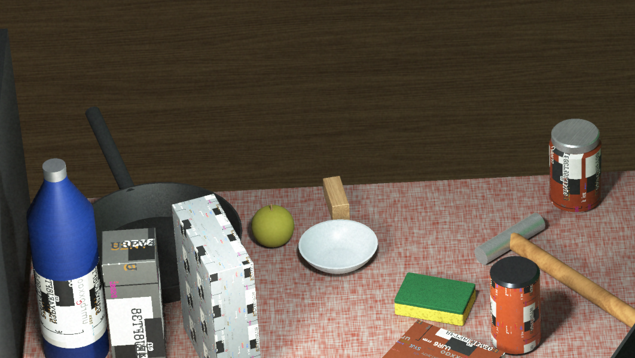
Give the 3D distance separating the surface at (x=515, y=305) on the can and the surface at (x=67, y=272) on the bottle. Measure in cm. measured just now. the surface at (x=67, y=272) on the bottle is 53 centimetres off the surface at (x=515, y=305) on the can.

53 cm.

